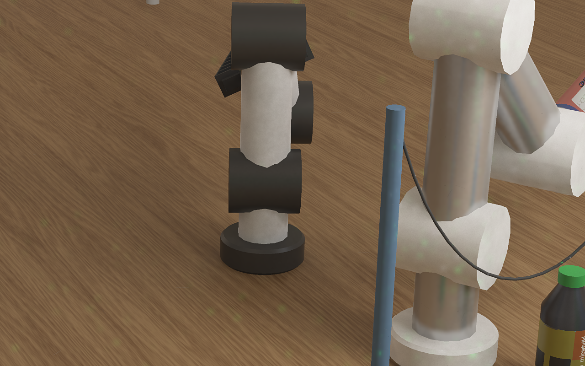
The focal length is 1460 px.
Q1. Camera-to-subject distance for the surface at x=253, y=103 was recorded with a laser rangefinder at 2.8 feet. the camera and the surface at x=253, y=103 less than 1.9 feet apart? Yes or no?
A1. No

